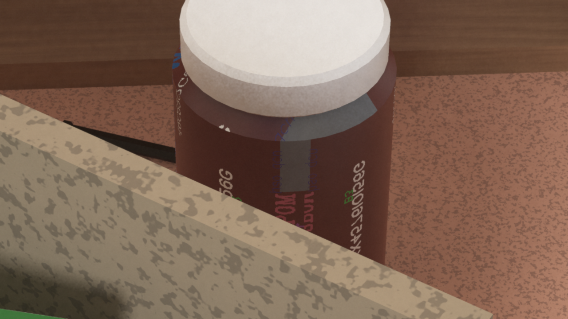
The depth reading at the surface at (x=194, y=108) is 56.5 cm.
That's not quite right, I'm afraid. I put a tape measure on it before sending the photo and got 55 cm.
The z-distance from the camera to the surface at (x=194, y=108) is 55 cm.
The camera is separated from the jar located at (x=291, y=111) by 53.7 cm.
